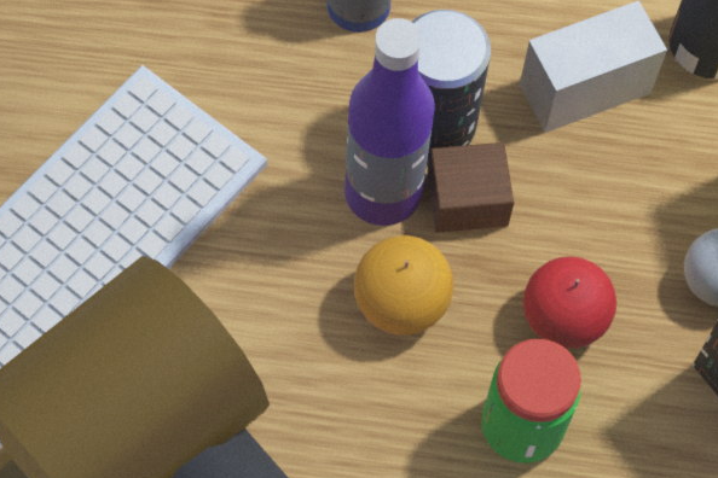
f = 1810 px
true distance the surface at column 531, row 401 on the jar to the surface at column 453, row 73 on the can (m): 0.25
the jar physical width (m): 0.06
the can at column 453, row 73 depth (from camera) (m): 1.3
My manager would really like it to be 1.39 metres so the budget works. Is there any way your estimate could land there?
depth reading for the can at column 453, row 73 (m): 1.3
